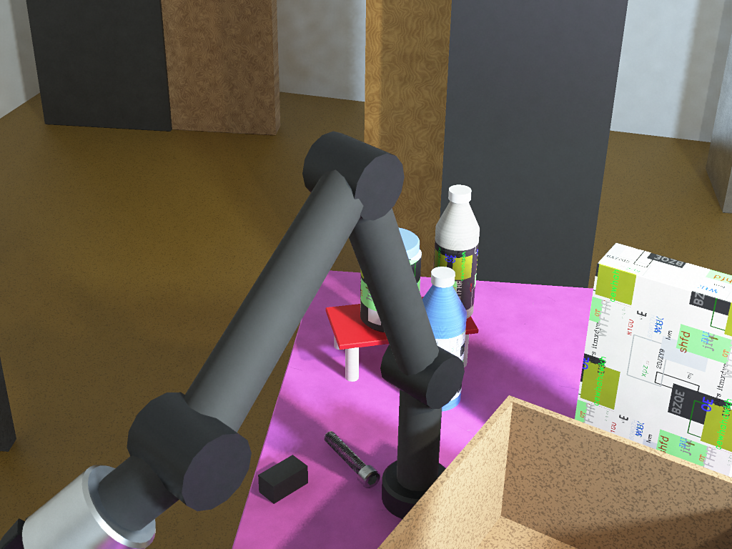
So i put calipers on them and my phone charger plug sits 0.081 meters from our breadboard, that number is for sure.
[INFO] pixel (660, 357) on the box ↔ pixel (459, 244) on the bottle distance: 0.362 meters
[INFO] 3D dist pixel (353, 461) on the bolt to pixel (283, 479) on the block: 0.094 meters
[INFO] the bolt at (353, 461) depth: 1.295 meters
